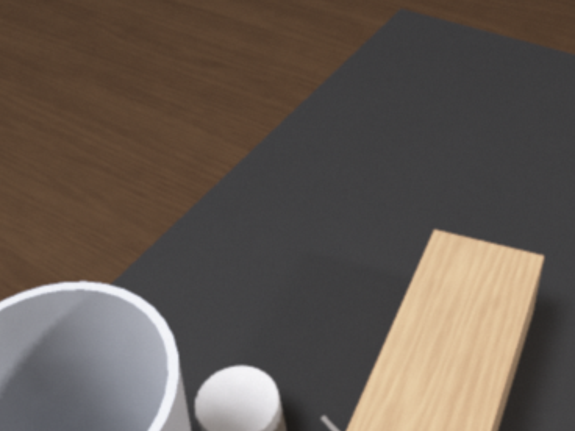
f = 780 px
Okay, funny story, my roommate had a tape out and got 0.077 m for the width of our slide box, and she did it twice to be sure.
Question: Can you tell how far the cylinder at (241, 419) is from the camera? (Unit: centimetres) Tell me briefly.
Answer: 31.1 cm.

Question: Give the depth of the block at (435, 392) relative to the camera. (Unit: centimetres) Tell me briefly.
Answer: Close to 29.9 cm.

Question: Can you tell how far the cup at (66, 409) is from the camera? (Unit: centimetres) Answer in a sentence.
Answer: The depth is 29 cm.

